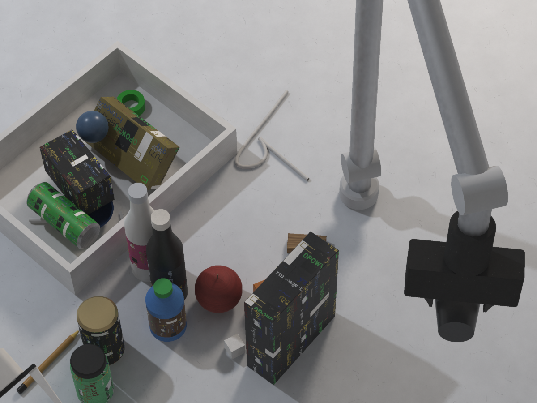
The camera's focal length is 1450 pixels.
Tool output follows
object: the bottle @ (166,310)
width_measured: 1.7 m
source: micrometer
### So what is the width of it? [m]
It looks closer to 0.06 m, so I'd double-check that 1.7 m.

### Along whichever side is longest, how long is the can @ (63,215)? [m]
around 0.14 m

